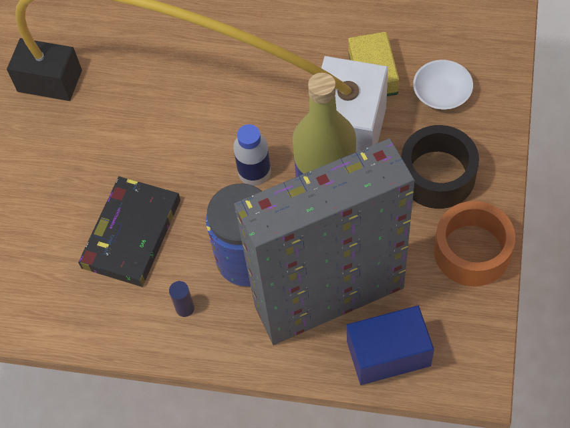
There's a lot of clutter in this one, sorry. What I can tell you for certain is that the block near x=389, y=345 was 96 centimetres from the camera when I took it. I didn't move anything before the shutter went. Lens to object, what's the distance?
You said it's 96 centimetres.
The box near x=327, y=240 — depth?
That's 87.5 centimetres.
